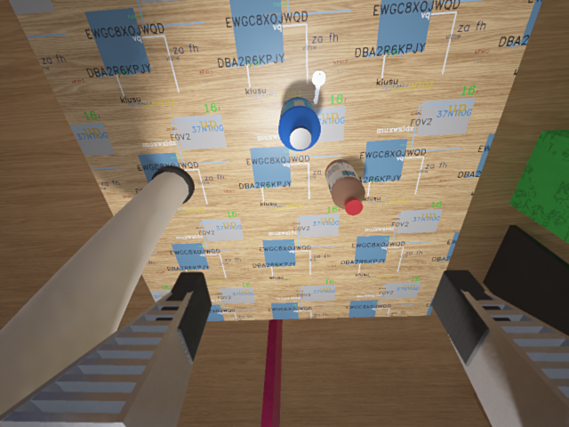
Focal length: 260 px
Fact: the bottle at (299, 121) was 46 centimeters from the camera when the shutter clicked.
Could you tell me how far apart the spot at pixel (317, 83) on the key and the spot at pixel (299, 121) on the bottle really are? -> 18.3 centimeters
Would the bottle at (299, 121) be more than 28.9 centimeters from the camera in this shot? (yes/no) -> Yes
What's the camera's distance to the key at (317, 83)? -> 58 centimeters
